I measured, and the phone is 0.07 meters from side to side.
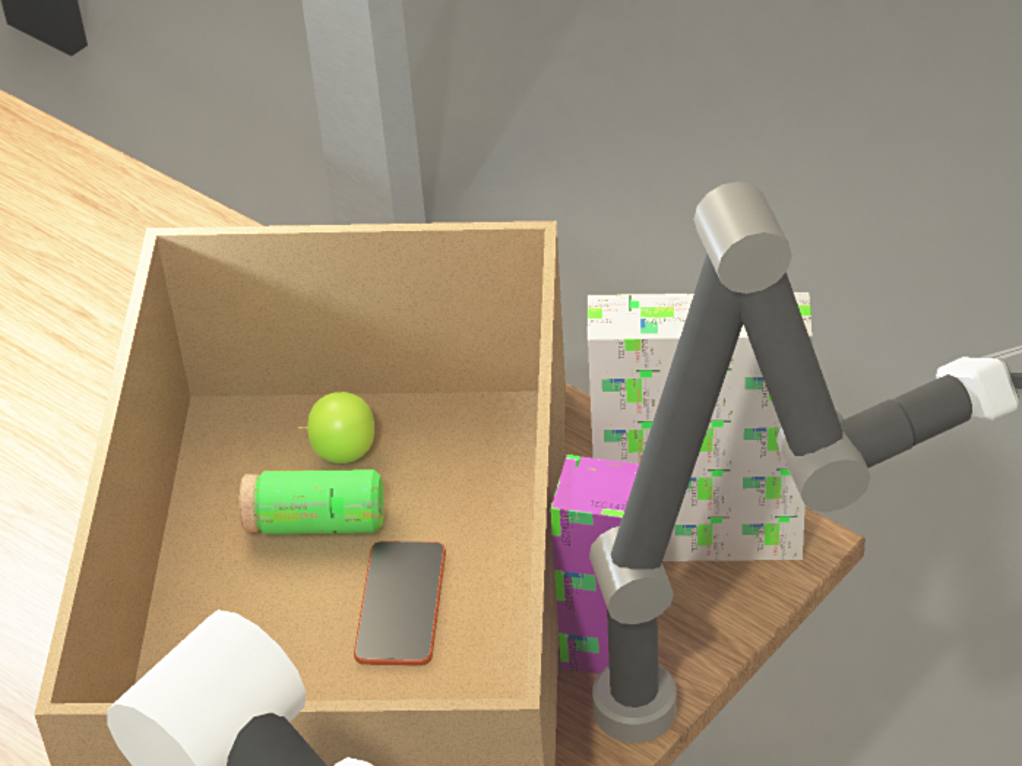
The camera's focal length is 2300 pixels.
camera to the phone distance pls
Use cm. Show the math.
Actual span ≈ 7.0 cm, as given
Edges: (363, 598), (437, 608)
Span in pixels = sqrt((437 - 363)^2 + (608 - 598)^2) = 75 px
Depth = focal length * actual span / span in pixels = 2300 * 7.0 / 75 = 214.7 cm
